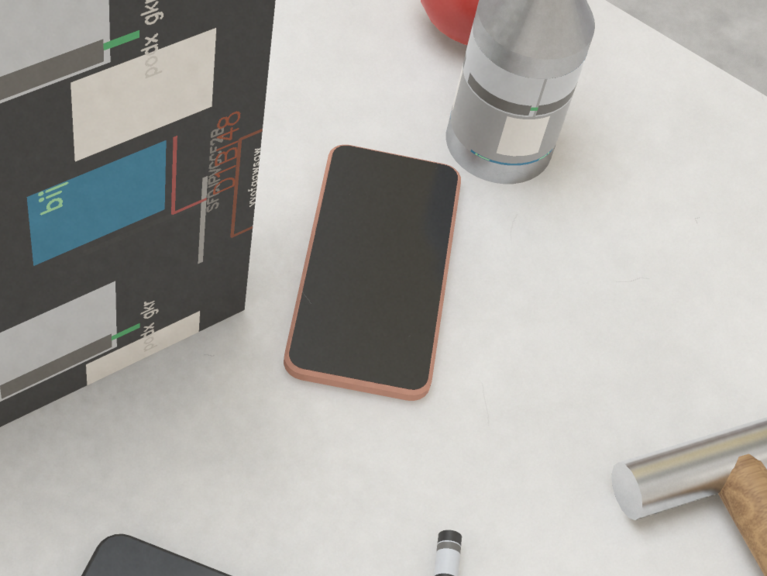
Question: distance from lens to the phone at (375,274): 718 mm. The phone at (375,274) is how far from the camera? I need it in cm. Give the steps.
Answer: Distance = 71.8 cm, as given
So the depth is 71.8 cm.
